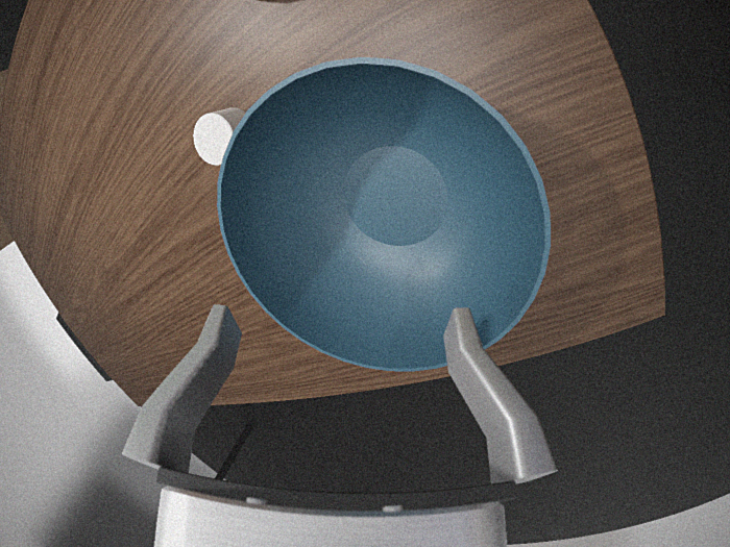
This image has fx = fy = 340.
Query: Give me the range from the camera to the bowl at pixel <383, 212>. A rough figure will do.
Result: ~10 inches
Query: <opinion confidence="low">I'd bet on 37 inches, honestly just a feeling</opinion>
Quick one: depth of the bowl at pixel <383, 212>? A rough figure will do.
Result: ~10 inches
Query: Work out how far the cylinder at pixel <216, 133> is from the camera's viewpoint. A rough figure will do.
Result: ~9 inches
